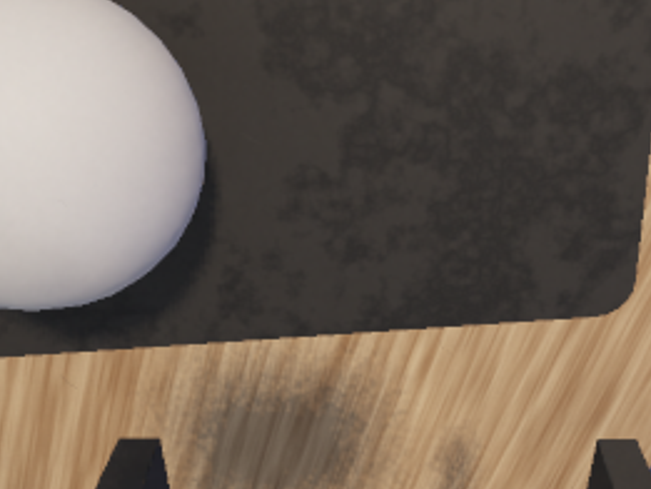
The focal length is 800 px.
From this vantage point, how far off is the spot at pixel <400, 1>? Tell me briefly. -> The spot at pixel <400, 1> has a depth from the camera of 20.7 centimetres.
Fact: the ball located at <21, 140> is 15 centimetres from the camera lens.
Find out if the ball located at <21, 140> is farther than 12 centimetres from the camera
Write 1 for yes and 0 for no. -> 1
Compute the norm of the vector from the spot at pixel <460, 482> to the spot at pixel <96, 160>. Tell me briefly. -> Between the spot at pixel <460, 482> and the spot at pixel <96, 160>, the distance is 17.4 centimetres.
